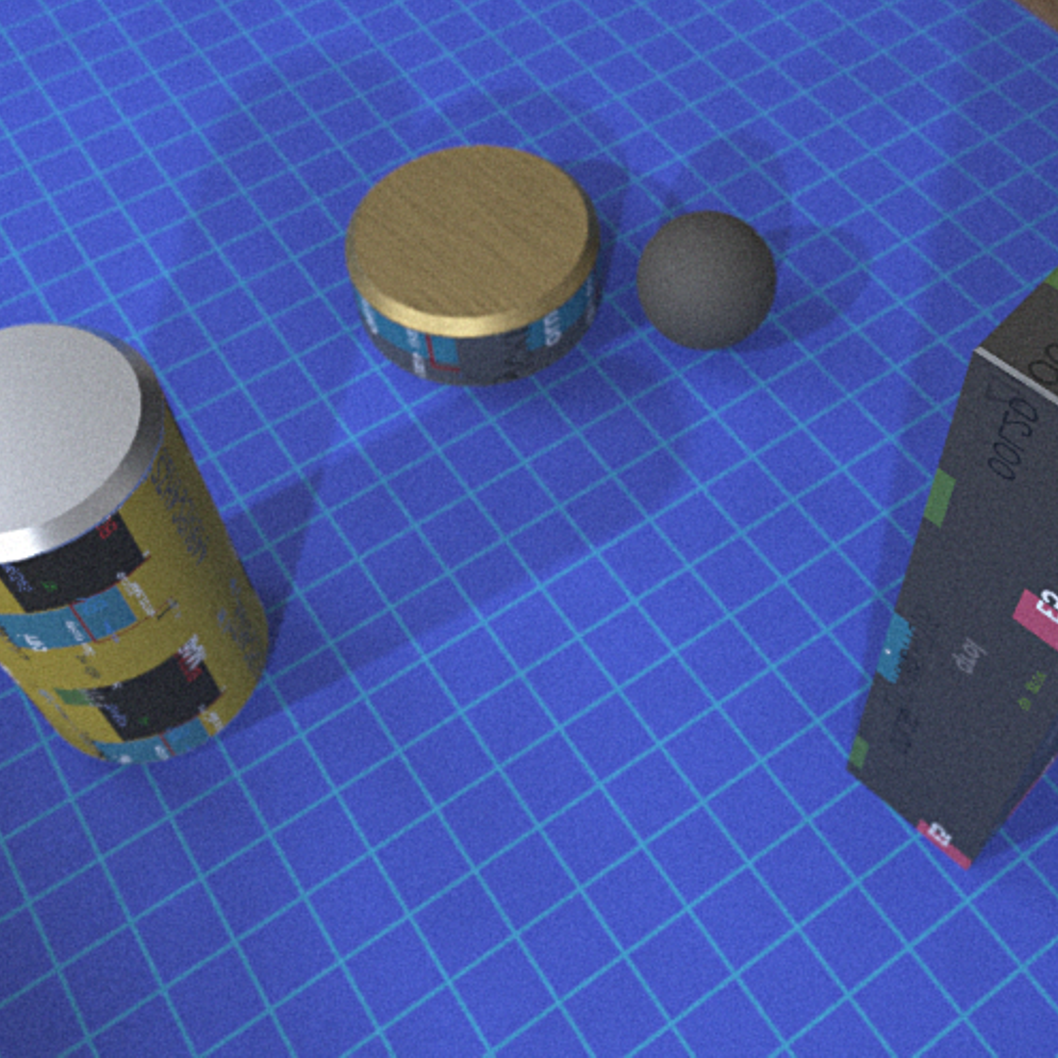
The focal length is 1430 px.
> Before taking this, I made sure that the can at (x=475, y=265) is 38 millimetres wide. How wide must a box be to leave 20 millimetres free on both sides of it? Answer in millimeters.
78 millimetres
